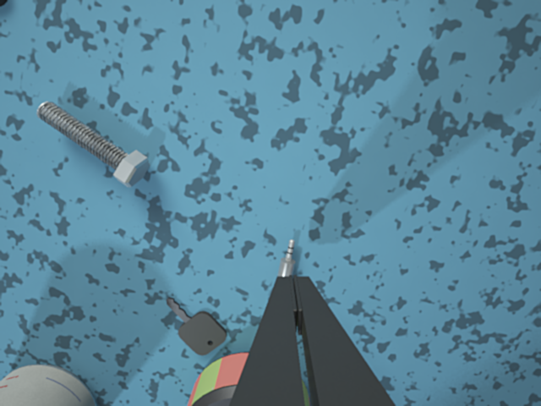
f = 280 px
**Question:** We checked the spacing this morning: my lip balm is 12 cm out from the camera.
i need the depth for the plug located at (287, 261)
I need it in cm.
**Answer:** 17.5

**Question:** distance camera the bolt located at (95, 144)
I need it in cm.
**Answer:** 15.5

